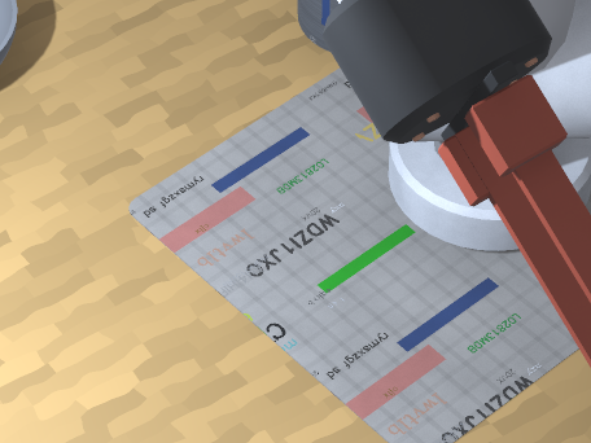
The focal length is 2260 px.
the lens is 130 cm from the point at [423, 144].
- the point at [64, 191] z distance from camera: 132.3 cm
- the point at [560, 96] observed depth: 121.8 cm
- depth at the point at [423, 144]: 130 cm
